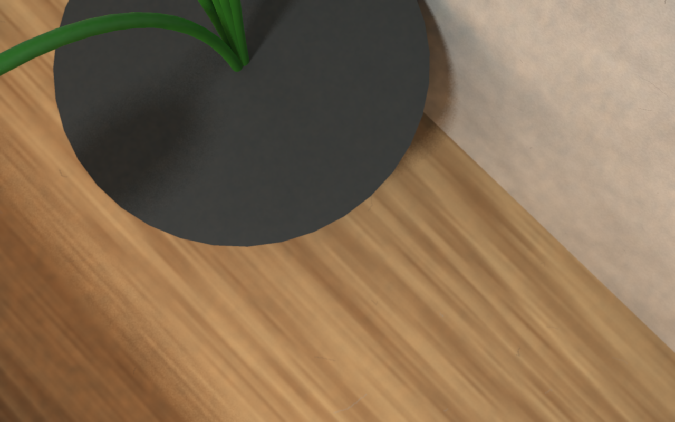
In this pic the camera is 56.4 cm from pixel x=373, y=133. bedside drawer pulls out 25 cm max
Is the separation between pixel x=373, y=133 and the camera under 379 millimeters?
no

